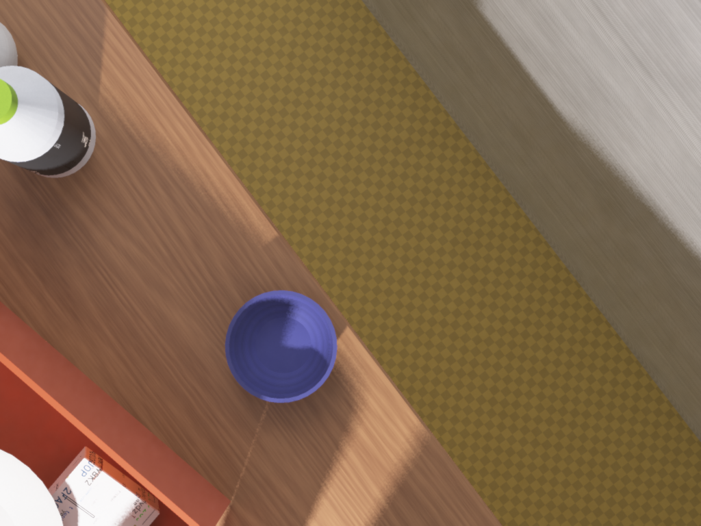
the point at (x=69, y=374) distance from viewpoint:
780 mm
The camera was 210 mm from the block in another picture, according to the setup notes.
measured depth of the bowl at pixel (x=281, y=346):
813 mm
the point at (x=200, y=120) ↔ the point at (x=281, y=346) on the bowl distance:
795 mm
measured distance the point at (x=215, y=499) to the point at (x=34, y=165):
275 mm
